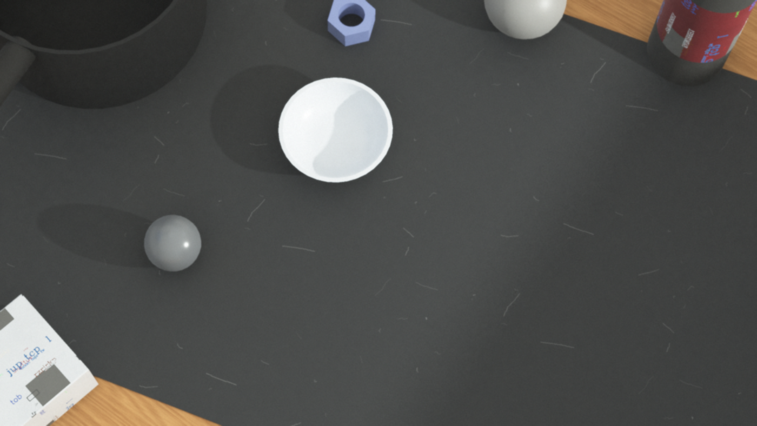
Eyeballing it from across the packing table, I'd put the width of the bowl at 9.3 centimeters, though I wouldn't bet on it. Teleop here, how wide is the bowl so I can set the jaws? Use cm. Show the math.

Distance from the camera ≈ 108.4 cm
Opposite edges: (278, 130), (392, 130)
Size in pixels = 392 - 278 = 114 px
Focal length ≈ 1500 px
Real size = distance from the camera · size in pixels / focal length = 108.4 · 114 / 1500 = 8.2 cm
